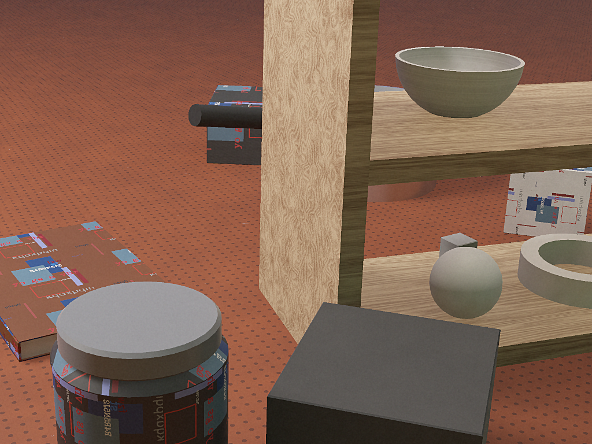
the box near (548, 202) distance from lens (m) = 0.92
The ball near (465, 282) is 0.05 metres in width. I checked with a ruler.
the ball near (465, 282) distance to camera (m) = 0.63
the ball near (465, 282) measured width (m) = 0.05
